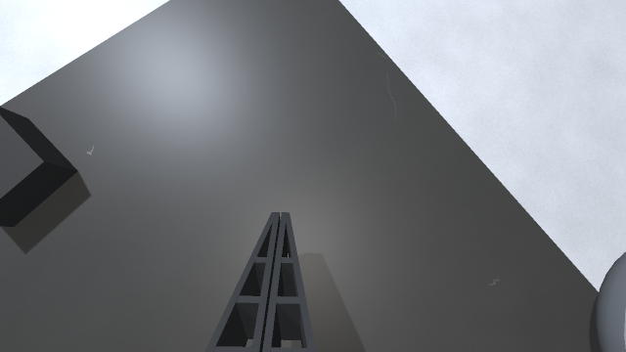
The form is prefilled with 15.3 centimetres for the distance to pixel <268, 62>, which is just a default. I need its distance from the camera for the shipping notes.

13.2 centimetres.

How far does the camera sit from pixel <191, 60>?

13 centimetres.

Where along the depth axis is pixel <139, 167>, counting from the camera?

12.2 centimetres.

